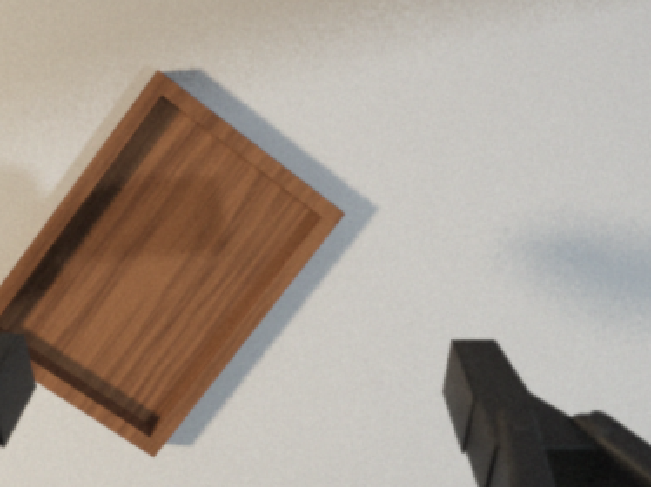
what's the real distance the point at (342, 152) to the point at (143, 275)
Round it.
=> roughly 10 cm
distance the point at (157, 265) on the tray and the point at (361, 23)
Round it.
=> roughly 13 cm
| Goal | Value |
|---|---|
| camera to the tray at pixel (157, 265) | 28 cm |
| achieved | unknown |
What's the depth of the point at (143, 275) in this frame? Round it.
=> roughly 26 cm
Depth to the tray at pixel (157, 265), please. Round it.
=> roughly 26 cm
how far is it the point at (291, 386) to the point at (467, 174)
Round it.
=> roughly 12 cm
